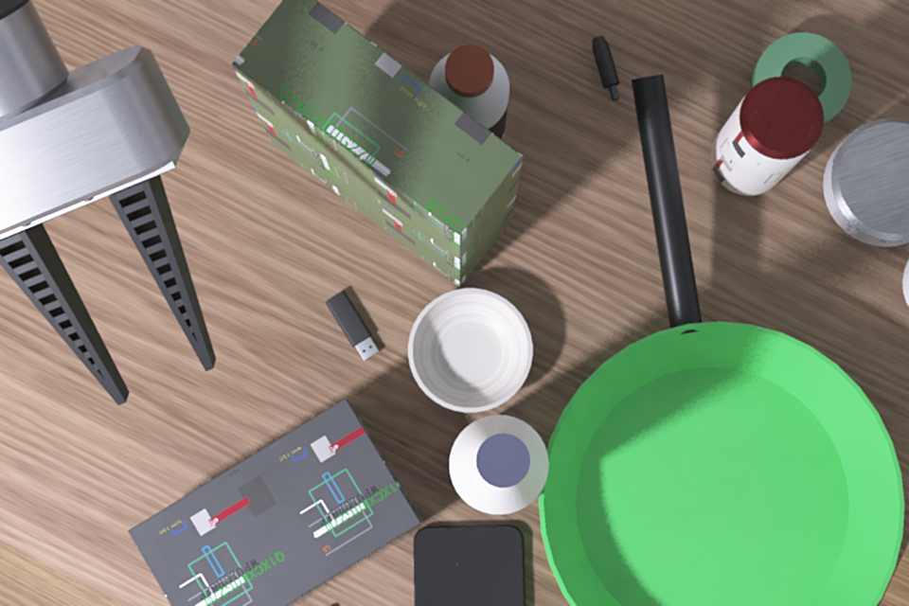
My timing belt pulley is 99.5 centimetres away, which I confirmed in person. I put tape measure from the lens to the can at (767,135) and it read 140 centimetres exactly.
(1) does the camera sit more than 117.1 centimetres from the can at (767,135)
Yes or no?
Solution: yes
